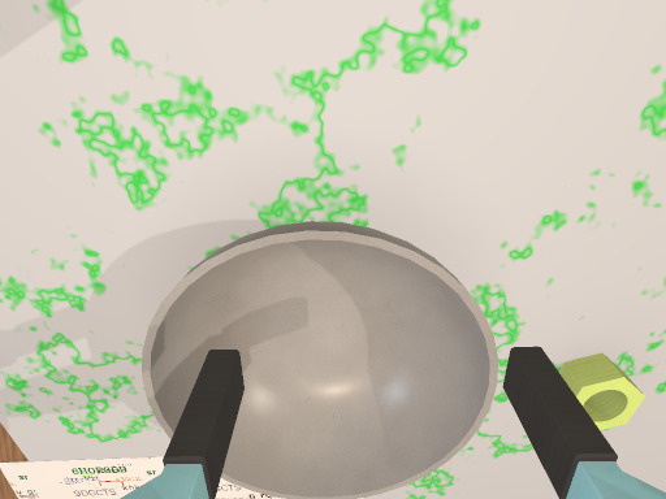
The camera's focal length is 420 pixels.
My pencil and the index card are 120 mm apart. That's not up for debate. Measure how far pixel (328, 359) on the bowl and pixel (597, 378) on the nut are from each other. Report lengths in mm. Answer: 126 mm
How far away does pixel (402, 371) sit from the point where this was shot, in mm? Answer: 196 mm
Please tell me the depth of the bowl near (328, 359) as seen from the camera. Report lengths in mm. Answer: 202 mm
